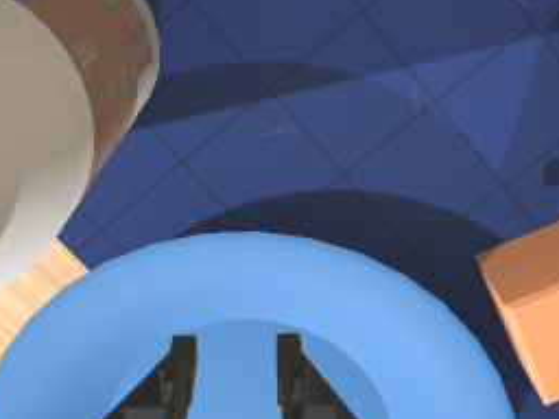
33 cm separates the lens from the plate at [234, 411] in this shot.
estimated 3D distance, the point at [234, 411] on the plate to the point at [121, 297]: 7.5 cm
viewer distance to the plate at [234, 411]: 33 cm
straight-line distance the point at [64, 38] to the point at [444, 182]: 17.1 cm
